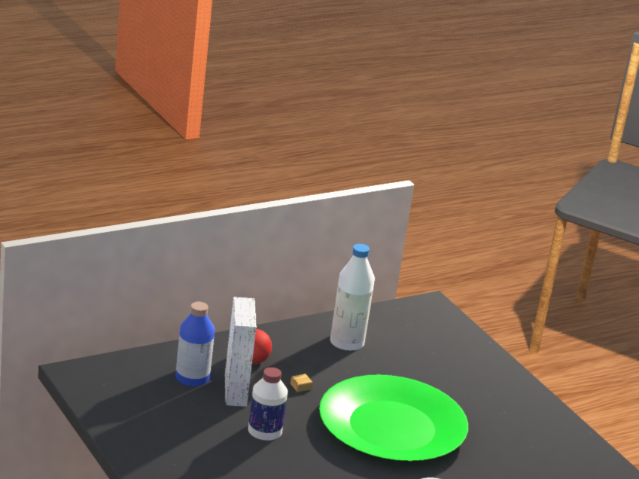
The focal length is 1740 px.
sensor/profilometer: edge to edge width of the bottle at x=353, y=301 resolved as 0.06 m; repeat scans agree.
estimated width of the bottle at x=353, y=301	0.06 m
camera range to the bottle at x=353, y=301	3.01 m
